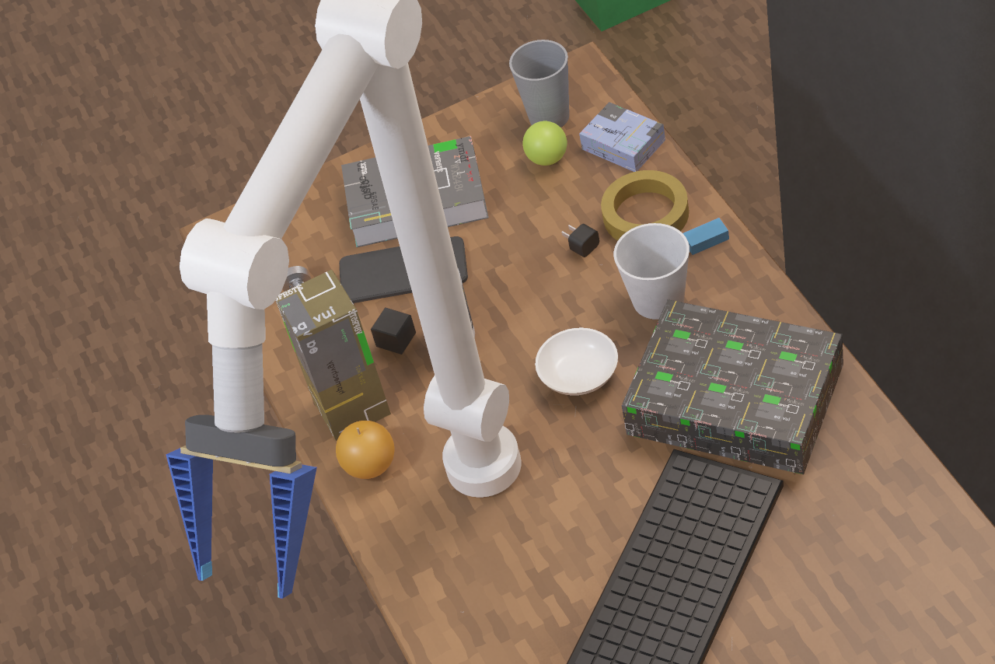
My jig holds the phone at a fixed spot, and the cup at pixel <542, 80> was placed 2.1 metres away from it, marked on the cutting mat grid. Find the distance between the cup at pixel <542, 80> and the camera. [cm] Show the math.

Distance from the camera = 210.0 cm (your figure)
Answer: 210.0 cm
